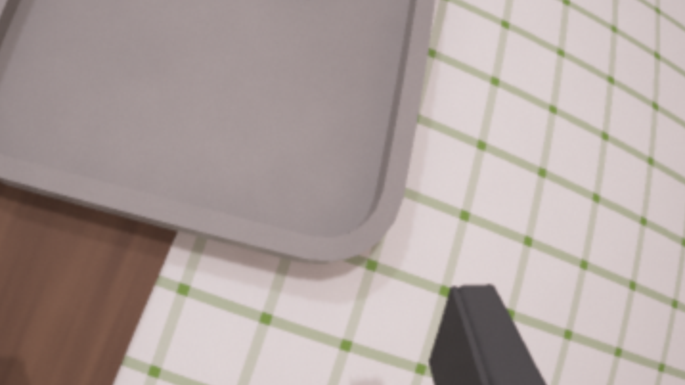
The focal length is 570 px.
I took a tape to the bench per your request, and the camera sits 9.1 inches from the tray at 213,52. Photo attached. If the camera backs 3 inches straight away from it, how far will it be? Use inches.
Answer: 12.1
